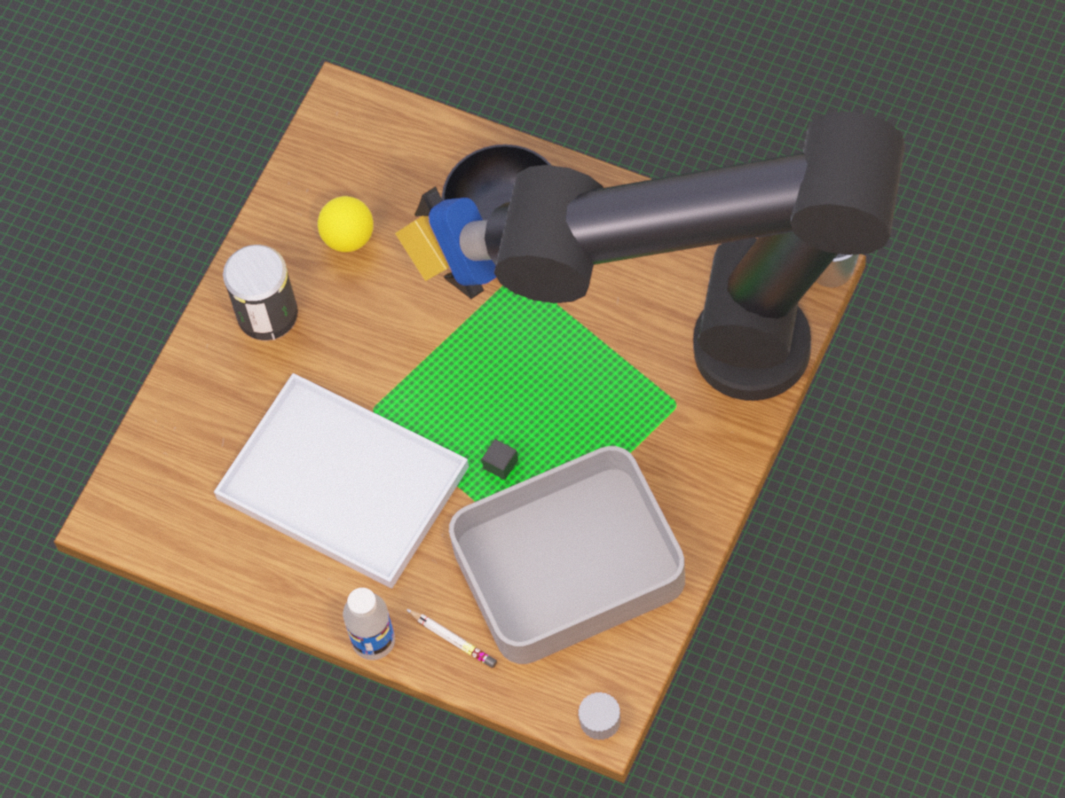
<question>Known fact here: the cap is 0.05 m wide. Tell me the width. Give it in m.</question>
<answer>0.05 m</answer>
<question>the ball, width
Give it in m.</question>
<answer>0.07 m</answer>
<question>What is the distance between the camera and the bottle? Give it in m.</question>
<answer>3.87 m</answer>
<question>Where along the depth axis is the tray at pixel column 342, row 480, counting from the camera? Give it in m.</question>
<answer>4.06 m</answer>
